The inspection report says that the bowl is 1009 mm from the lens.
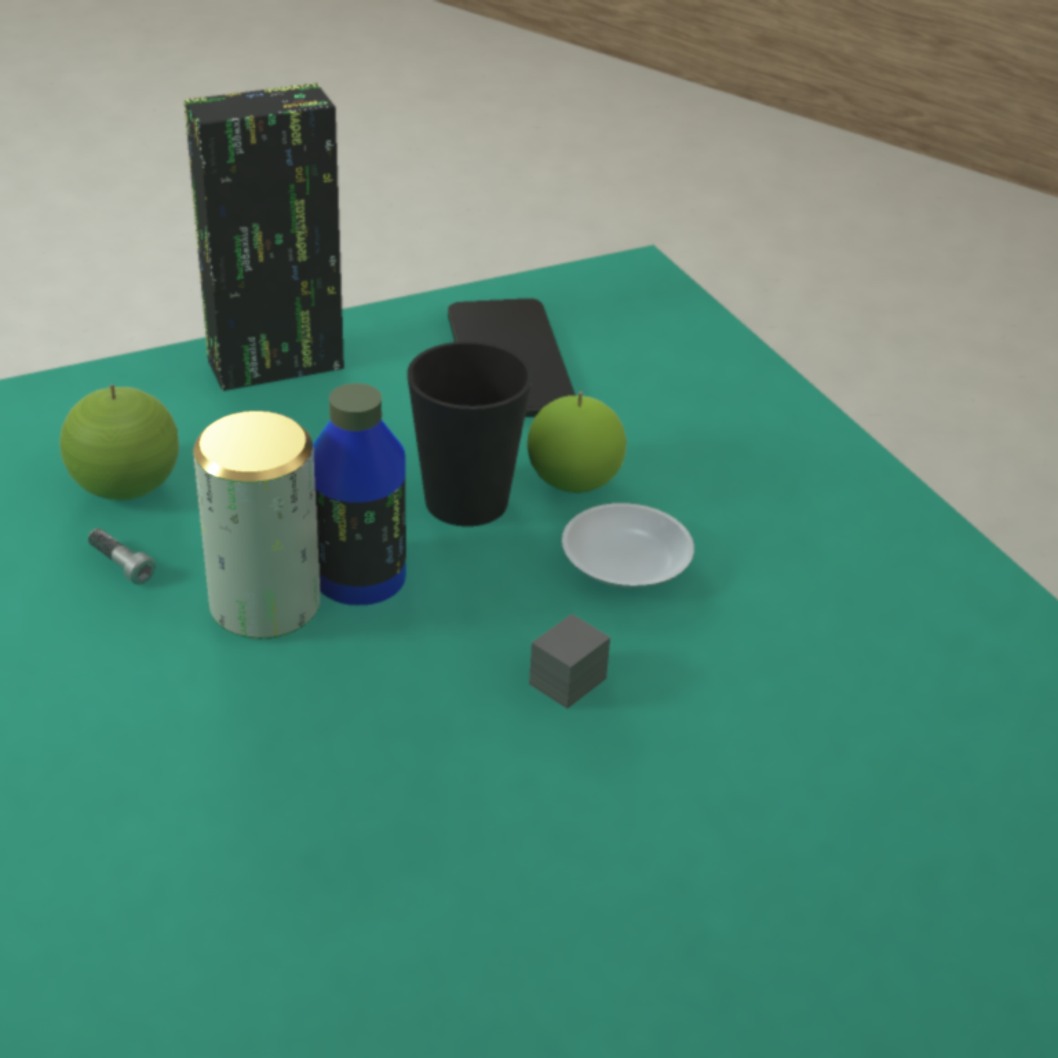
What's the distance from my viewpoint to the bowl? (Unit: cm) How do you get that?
Distance from the camera ≈ 100.9 cm (given)
No estimate is needed, so the answer is 100.9 cm.
